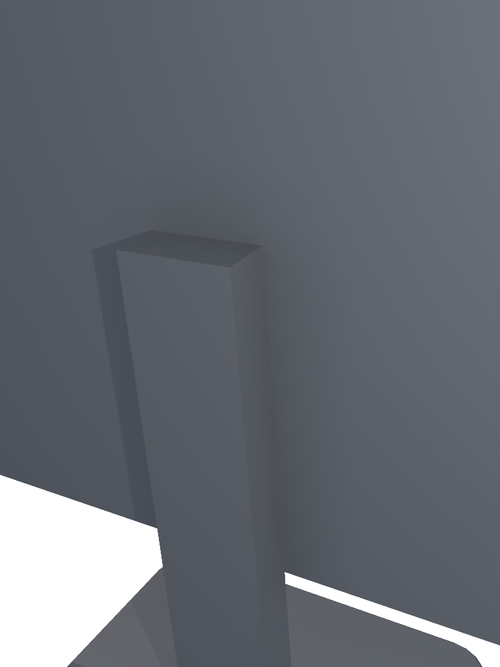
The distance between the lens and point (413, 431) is 35.6 cm.
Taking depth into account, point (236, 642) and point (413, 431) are 15.2 cm apart.
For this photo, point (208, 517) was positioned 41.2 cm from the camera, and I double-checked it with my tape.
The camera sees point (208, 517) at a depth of 41.2 cm.
